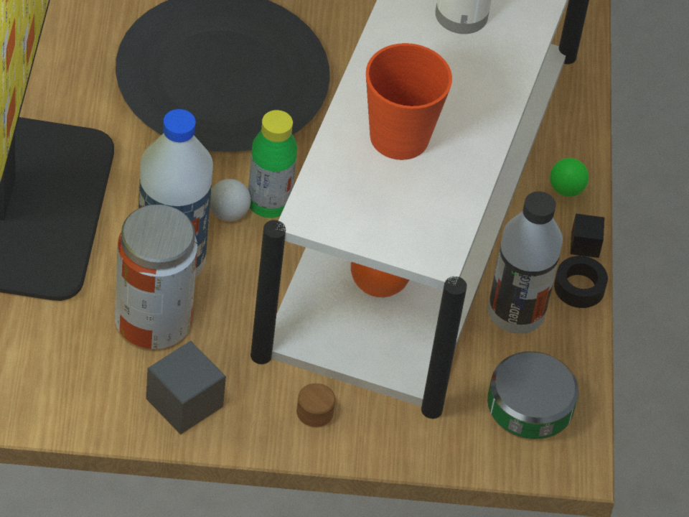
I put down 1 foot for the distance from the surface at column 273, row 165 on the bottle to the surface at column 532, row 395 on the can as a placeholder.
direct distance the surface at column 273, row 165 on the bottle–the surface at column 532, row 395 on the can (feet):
1.1
